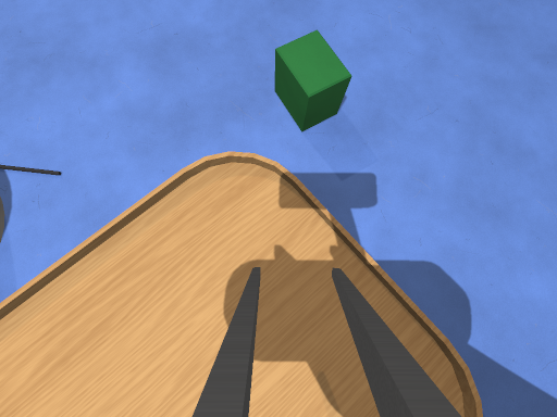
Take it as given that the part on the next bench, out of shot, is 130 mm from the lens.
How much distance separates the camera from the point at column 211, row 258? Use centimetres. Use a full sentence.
The camera is separated from the point at column 211, row 258 by 18.9 centimeters.
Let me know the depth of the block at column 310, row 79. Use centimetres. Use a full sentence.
In camera coordinates, the block at column 310, row 79 has a depth of 17.7 centimeters.
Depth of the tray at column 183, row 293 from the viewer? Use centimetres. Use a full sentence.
The camera sees the tray at column 183, row 293 at a depth of 18.3 centimeters.
